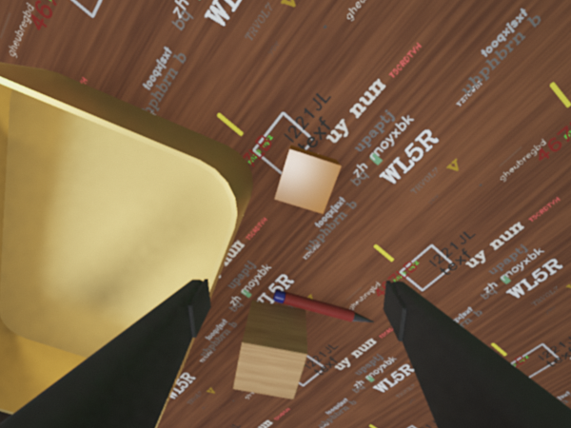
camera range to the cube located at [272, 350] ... 202 mm
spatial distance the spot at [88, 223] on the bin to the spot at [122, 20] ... 148 mm
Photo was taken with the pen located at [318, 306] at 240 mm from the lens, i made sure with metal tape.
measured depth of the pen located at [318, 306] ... 240 mm
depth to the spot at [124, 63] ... 186 mm
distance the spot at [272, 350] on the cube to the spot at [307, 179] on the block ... 129 mm
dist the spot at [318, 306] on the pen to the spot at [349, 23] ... 212 mm
